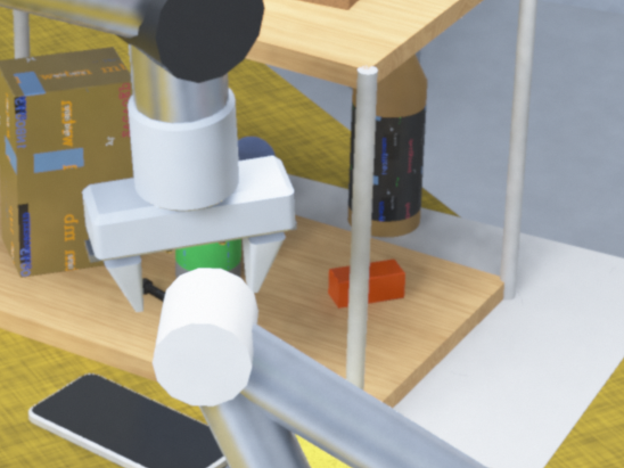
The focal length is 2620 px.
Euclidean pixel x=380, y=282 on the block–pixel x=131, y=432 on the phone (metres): 0.26
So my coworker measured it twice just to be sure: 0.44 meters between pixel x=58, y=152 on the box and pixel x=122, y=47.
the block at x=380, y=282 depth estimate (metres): 1.91
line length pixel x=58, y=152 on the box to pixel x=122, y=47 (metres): 0.44
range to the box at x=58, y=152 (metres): 1.9
